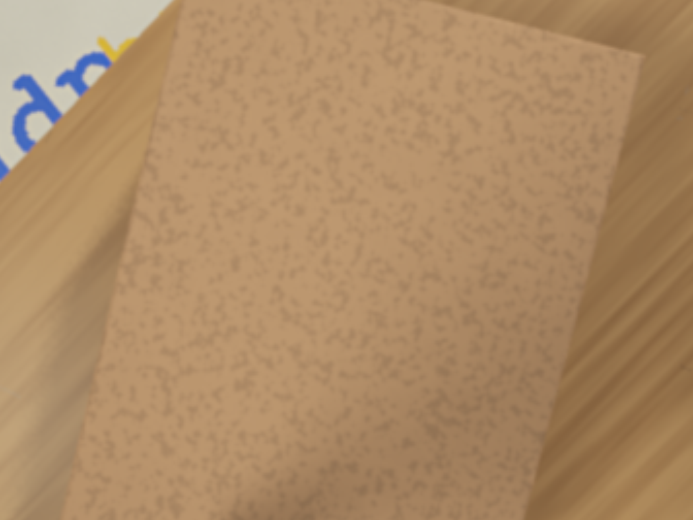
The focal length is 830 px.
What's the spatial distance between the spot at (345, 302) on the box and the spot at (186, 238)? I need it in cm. It's about 3.2 cm.
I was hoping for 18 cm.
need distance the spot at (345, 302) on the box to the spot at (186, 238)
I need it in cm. My estimate is 3.2 cm.
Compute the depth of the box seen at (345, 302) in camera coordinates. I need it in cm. Estimated at 15.7 cm.
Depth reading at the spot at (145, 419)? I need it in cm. Approximately 15.6 cm.
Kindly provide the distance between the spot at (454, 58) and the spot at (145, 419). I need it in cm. Approximately 8.9 cm.
